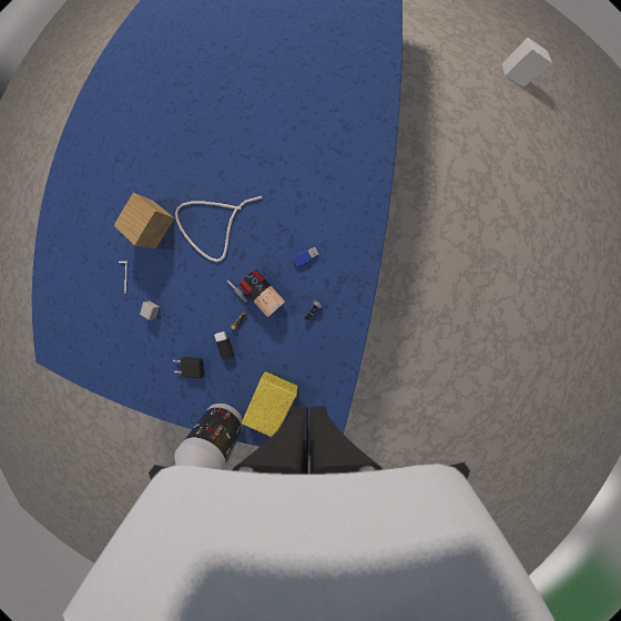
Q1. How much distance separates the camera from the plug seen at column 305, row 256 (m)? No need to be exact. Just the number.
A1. 0.37

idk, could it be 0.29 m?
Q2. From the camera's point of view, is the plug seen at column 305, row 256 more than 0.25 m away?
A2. Yes

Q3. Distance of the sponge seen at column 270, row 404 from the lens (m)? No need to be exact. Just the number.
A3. 0.37

